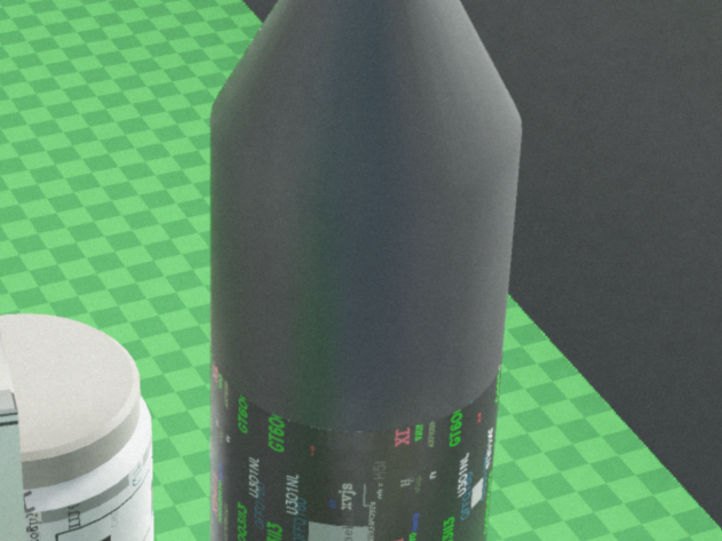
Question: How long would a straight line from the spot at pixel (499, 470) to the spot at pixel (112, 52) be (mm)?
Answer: 371

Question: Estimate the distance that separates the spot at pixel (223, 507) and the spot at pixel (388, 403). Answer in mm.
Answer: 79

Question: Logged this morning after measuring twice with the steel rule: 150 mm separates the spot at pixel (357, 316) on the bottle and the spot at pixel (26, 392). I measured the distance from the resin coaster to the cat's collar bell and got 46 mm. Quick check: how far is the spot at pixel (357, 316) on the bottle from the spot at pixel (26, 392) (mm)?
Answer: 150

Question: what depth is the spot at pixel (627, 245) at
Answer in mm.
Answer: 1226

